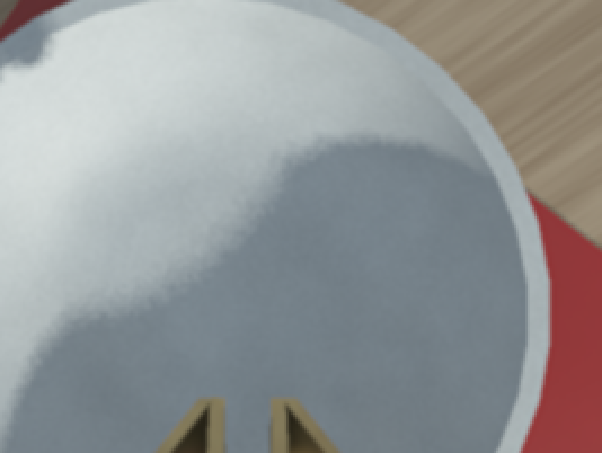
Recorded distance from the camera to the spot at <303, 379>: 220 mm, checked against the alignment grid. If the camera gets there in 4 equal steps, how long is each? 55 mm.
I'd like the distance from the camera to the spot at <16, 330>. 212 mm.
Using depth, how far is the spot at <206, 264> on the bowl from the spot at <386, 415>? 54 mm.
